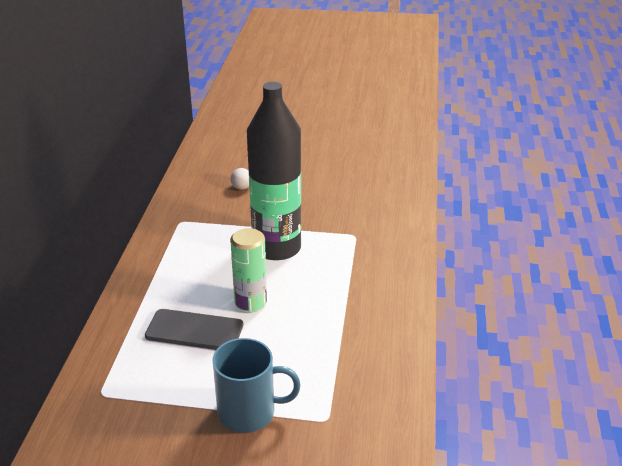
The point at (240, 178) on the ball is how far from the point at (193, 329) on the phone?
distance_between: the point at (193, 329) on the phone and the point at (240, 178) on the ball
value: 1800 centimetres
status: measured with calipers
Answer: 1800 centimetres can't be right. It looks like about 40.9 centimetres.
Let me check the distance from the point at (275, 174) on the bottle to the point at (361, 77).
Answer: 79 centimetres
